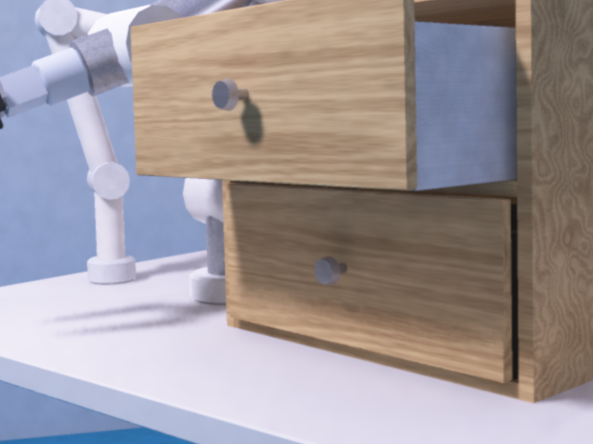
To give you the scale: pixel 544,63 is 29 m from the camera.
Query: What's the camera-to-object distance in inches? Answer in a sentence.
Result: That 29 m doesn't fit this picture. I'd estimate 29.4 inches.
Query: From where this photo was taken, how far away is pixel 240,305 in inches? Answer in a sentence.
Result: It's roughly 40 inches from the lens.
